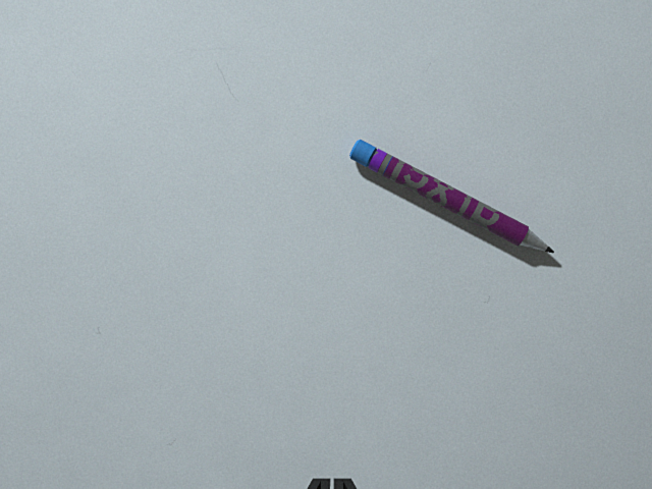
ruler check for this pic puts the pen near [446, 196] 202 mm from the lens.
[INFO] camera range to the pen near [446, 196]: 202 mm
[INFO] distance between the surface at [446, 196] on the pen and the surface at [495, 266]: 29 mm
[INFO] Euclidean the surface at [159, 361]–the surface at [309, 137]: 93 mm
